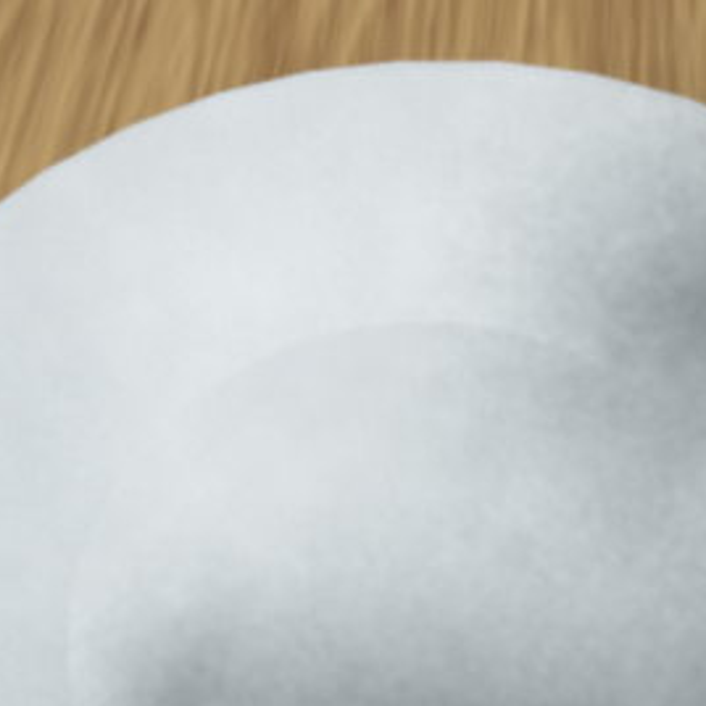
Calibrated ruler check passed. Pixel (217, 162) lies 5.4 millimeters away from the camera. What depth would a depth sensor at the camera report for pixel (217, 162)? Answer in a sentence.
Roughly 203 millimeters. The 5.4 millimeters figure must have the wrong number or unit.
